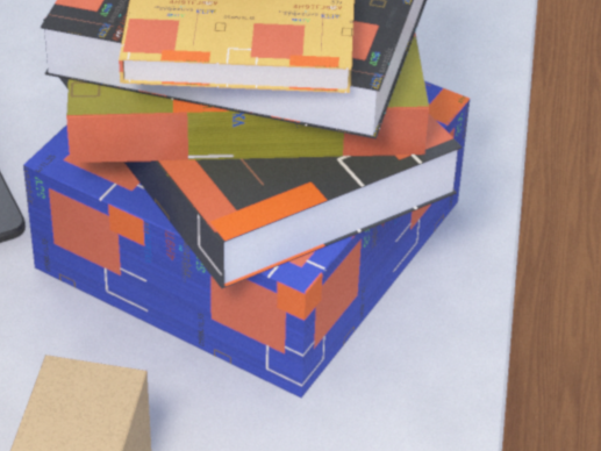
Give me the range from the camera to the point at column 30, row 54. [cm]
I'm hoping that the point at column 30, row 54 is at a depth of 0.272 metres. 122.7 centimetres.
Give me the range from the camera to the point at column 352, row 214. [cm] 97 centimetres.
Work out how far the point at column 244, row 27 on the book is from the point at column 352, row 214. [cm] 12.5 centimetres.
